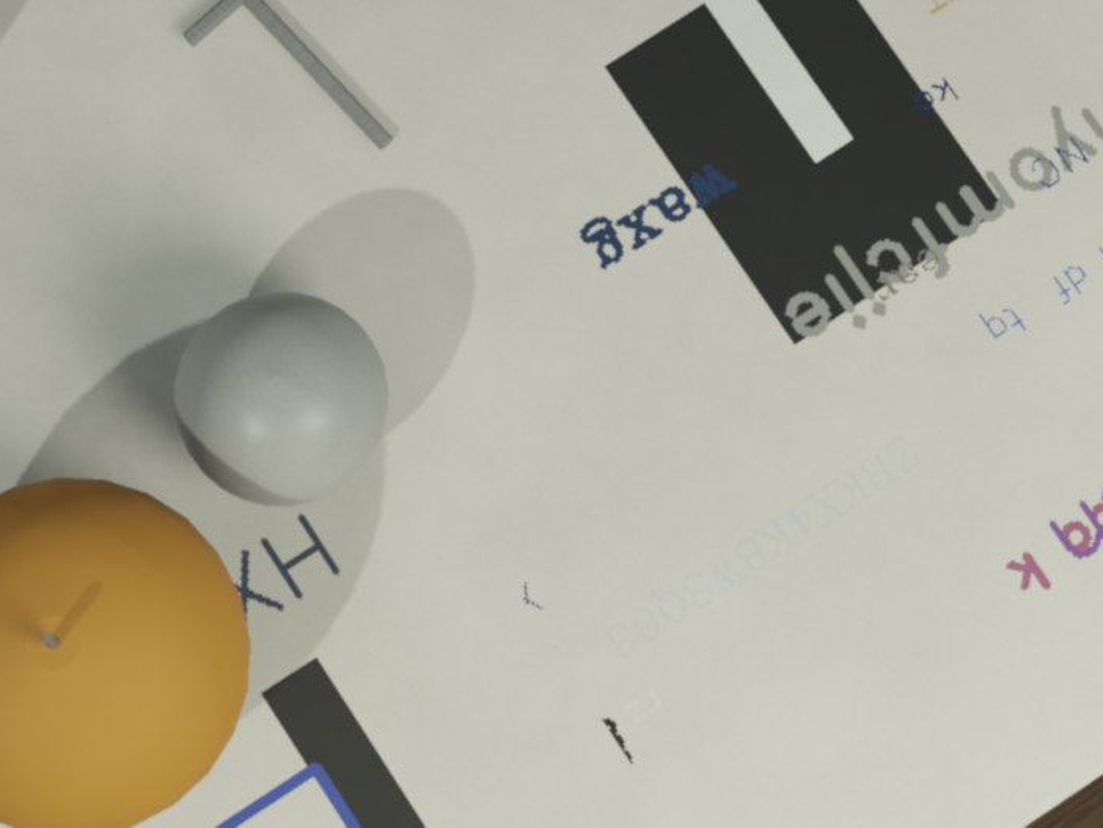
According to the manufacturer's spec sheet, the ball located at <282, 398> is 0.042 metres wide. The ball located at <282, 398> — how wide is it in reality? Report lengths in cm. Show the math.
True span ~ 4.2 cm (your figure)
Answer: 4.2 cm
